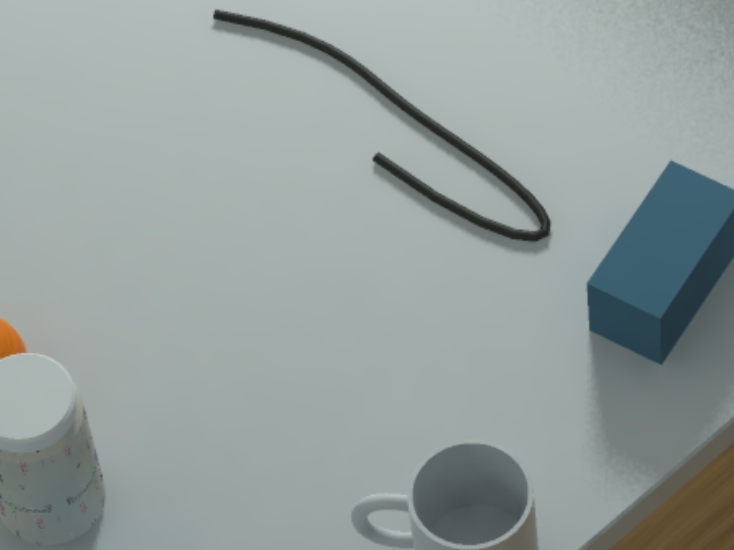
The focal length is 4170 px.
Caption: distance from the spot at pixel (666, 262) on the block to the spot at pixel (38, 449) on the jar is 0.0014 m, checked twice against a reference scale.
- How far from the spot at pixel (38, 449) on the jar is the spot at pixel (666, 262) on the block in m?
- That 0.0014 m doesn't fit this picture. I'd estimate 0.41 m.
